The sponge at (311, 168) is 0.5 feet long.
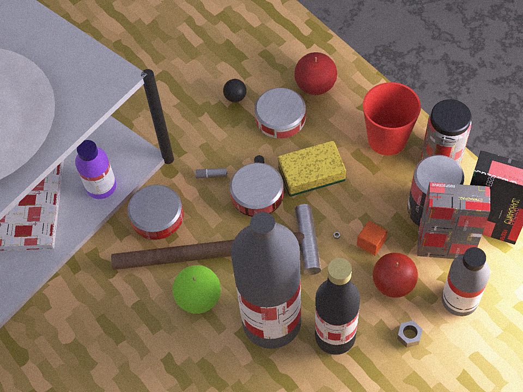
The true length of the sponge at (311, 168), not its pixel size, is 0.5 feet.
